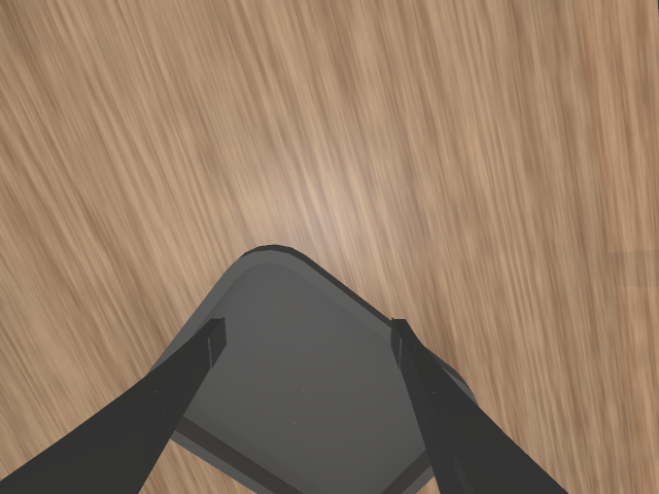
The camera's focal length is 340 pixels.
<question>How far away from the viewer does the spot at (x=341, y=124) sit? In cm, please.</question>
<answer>20.3 centimeters.</answer>
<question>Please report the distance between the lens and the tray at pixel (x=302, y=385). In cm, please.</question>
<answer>23.7 centimeters.</answer>
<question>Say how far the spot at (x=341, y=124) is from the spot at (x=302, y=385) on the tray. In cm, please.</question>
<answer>17.4 centimeters.</answer>
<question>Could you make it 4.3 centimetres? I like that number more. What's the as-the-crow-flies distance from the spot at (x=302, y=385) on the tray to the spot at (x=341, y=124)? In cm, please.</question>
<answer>17.4 centimeters.</answer>
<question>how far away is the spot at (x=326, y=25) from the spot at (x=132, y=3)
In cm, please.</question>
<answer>10.8 centimeters.</answer>
